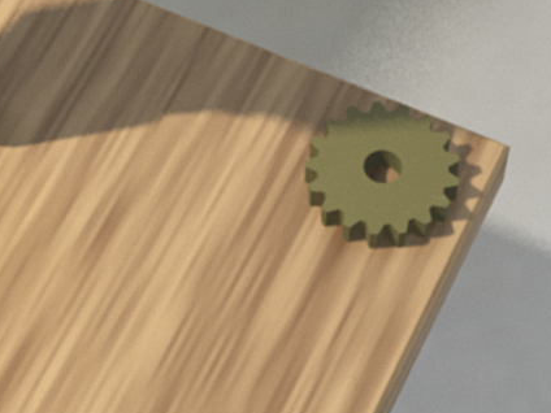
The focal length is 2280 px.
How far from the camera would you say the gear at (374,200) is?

The gear at (374,200) is at a depth of 86.2 cm.

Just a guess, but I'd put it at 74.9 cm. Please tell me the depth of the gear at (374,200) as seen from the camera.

The depth at the gear at (374,200) is 86.2 cm.

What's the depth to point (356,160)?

Relative to the camera, point (356,160) sits at a depth of 87 cm.

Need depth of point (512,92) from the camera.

The distance from the camera to point (512,92) is 162.9 cm.

